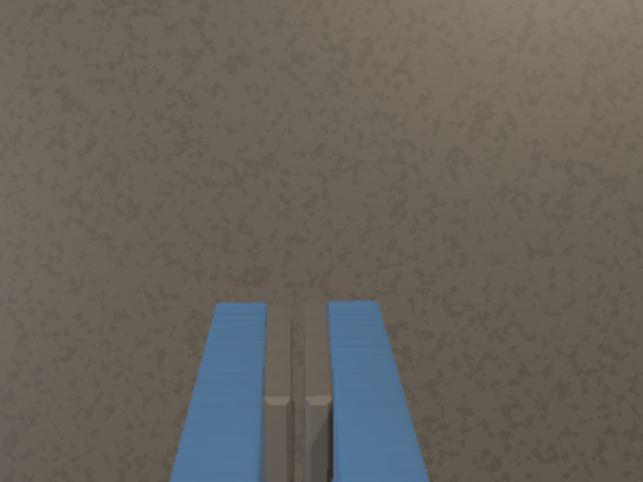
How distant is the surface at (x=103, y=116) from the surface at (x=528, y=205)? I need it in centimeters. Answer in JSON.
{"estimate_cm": 10.5}
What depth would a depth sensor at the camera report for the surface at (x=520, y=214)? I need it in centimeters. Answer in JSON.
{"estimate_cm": 20.8}
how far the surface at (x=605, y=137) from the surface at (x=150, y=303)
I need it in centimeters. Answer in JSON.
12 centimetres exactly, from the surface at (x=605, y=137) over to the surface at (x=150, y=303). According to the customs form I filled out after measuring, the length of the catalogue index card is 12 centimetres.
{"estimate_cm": 12}
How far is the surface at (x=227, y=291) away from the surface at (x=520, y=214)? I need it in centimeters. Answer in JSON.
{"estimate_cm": 7.5}
